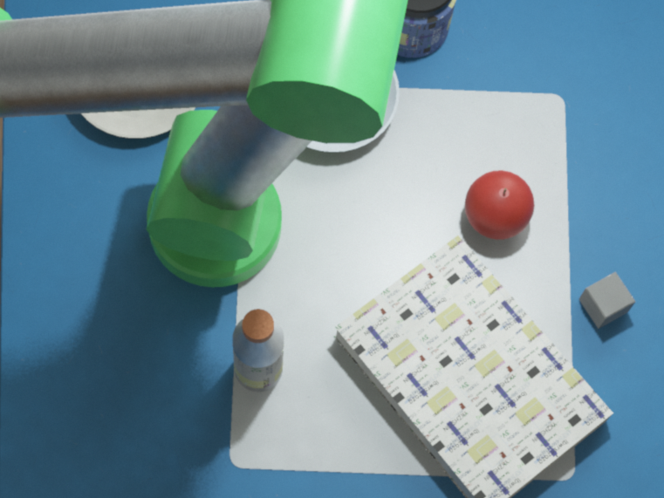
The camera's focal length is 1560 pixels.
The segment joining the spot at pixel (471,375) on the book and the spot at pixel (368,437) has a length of 12 cm.
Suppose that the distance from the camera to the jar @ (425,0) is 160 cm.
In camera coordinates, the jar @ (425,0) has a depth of 160 cm.
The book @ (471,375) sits 154 cm from the camera.
